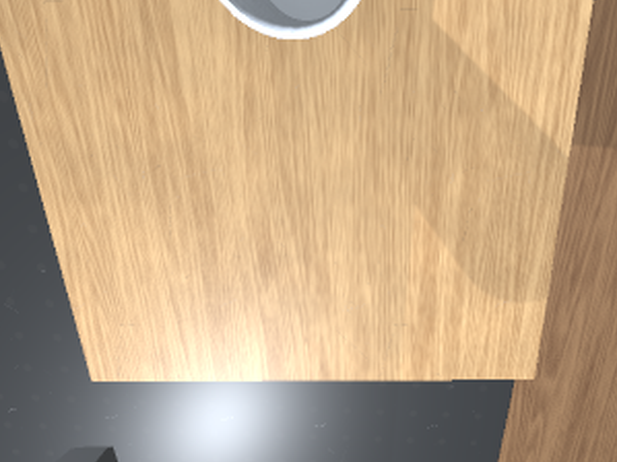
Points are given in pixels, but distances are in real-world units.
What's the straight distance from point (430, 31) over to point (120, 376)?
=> Approx. 13.5 inches.
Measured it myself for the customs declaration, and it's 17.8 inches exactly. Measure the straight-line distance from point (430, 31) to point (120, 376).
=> 17.8 inches.
